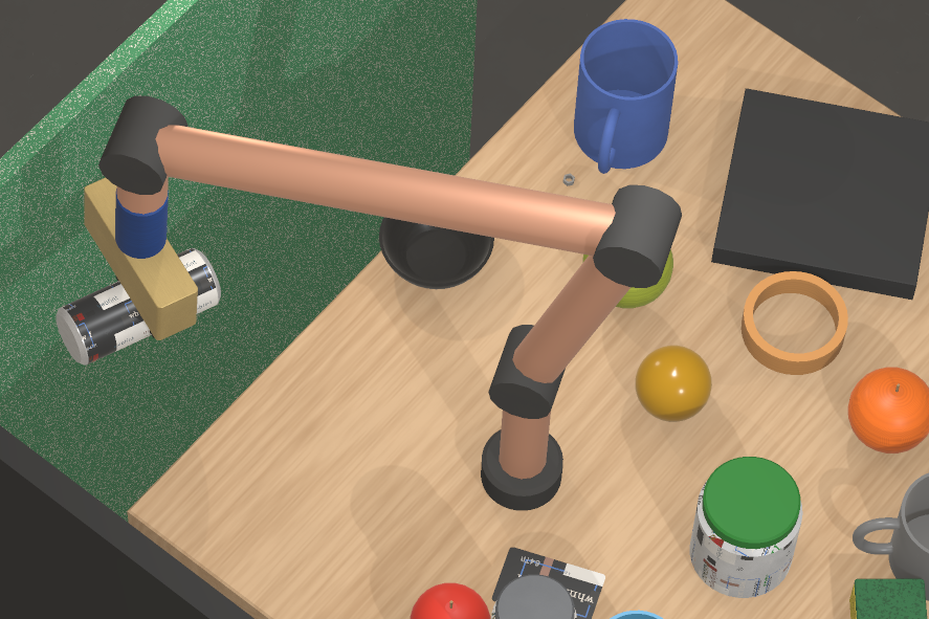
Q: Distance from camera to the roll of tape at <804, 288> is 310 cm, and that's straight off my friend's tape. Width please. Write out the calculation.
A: Depth ≈ 310.0 cm (as stated)
Endpoints: (744, 310), (844, 335)
Size in pixels = √((844 − 744)² + (335 − 310)²) = 103 px
Focal length ≈ 3480 px
Actual size = depth × size in pixels / focal length = 310.0 × 103 / 3480 = 9.2 cm
